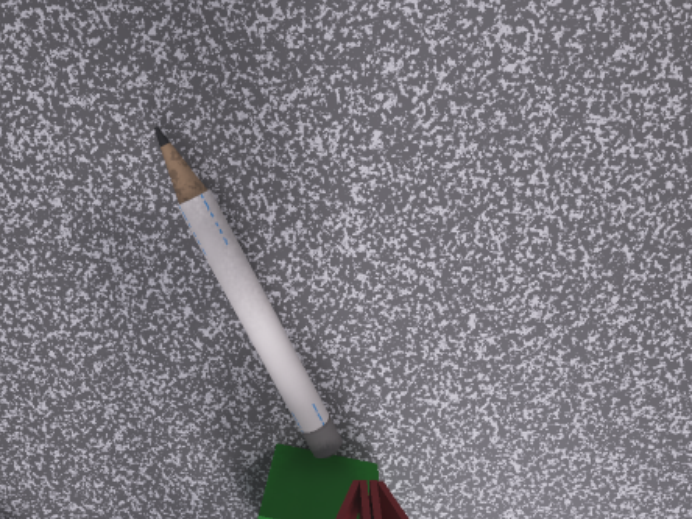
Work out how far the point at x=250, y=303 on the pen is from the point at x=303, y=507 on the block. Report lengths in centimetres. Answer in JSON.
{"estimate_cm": 5.4}

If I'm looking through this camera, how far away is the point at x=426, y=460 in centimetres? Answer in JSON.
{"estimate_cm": 17.2}

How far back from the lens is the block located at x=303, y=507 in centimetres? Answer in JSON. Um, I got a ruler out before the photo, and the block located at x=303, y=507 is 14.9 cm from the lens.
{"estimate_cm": 14.9}

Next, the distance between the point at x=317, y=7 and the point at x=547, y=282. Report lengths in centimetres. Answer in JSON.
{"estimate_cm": 9}

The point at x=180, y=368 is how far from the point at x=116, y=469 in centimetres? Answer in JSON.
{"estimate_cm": 4.1}

